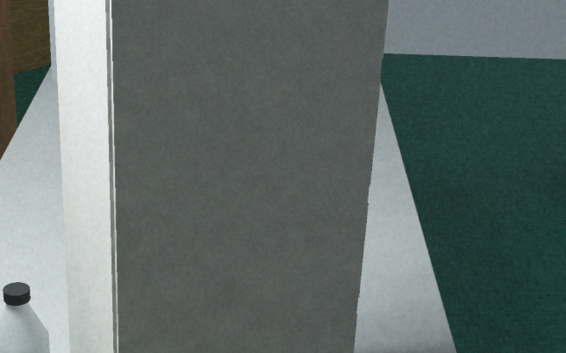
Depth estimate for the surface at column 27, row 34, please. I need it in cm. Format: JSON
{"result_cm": 518.2}
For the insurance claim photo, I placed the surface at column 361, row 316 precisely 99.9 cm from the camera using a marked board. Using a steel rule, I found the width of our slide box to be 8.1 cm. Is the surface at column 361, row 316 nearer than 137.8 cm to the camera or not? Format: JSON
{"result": true}
